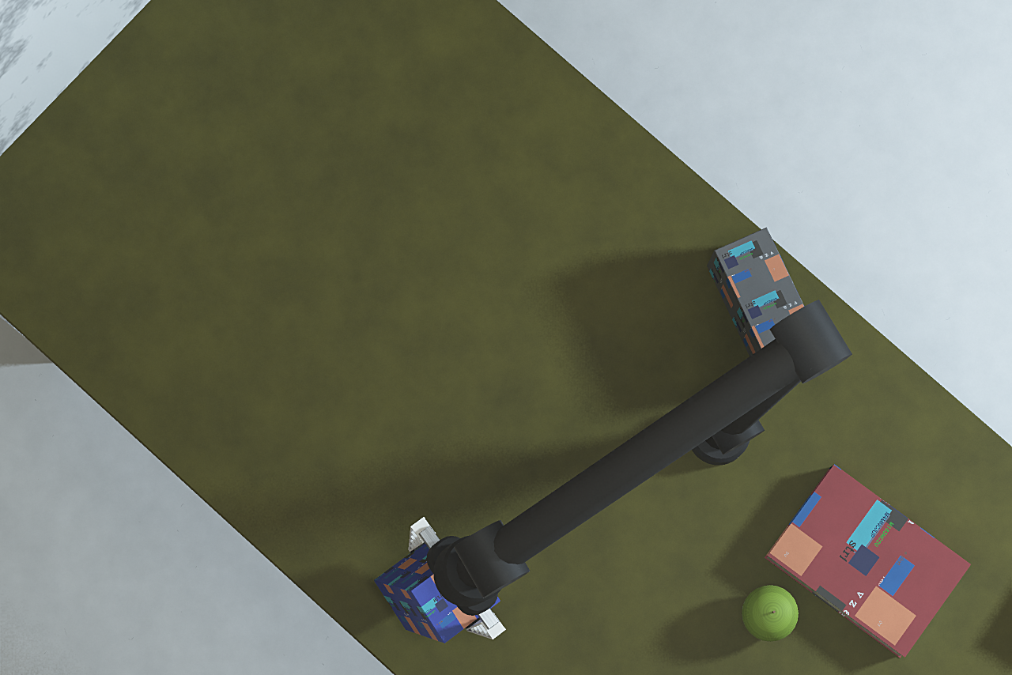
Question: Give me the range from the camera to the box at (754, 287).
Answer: 249 centimeters.

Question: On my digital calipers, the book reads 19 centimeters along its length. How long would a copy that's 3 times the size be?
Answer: 57 centimeters.

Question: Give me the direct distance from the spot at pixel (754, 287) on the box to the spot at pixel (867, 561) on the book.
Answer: 33 centimeters.

